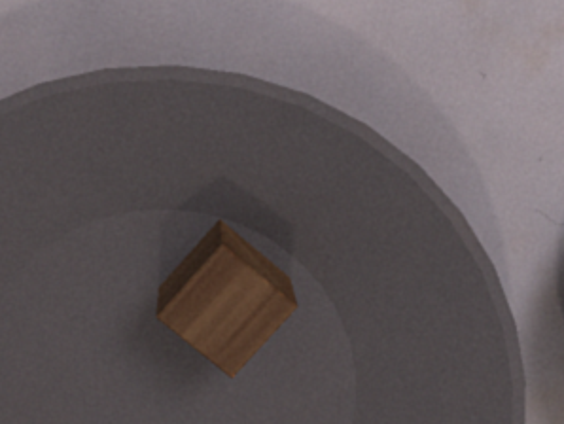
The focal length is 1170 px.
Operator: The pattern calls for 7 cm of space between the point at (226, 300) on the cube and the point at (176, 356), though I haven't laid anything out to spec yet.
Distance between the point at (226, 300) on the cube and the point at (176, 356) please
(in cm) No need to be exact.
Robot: 3 cm.
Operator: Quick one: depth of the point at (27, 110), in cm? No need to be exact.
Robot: 25 cm.
